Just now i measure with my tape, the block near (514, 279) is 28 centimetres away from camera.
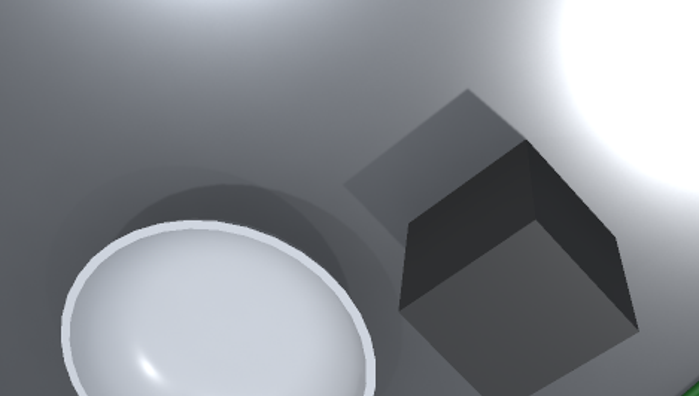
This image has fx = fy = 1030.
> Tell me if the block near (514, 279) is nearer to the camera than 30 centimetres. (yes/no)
yes
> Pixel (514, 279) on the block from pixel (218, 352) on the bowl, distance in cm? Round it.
13 centimetres
